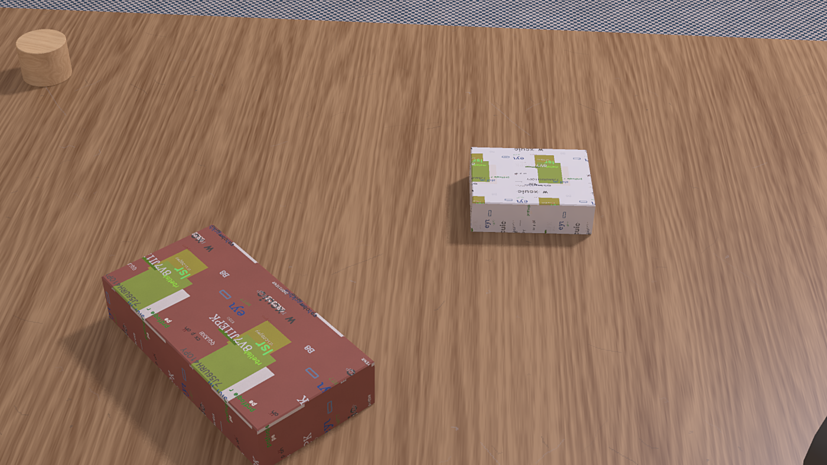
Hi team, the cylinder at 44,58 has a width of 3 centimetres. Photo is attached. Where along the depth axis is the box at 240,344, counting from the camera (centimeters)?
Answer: roughly 55 centimetres
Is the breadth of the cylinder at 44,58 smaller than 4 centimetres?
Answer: yes
